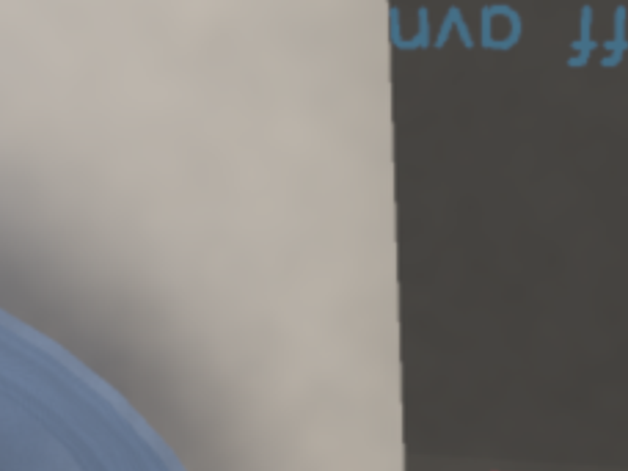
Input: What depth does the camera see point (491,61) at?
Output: roughly 0.165m
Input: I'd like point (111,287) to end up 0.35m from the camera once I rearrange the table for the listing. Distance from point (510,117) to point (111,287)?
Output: roughly 0.092m
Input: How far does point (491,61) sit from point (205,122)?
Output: roughly 0.061m
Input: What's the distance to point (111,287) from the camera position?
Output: roughly 0.227m
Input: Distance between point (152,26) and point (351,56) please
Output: roughly 0.034m
